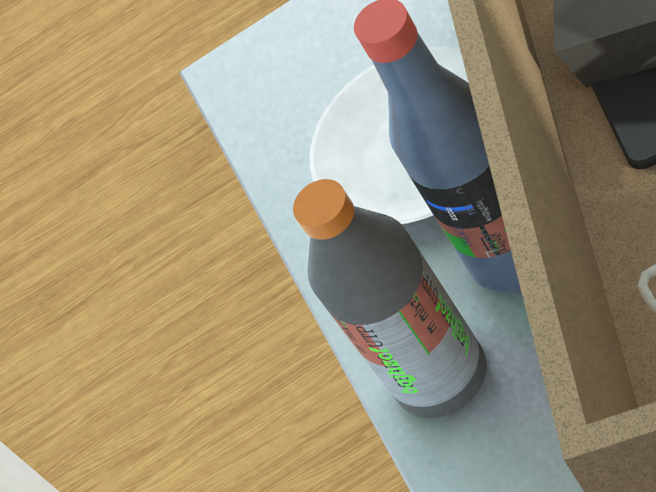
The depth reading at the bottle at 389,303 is 97 cm.
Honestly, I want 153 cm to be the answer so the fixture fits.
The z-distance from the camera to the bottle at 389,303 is 97 cm.
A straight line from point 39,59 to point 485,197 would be 193 cm long.
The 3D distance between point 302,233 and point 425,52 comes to 26 cm.
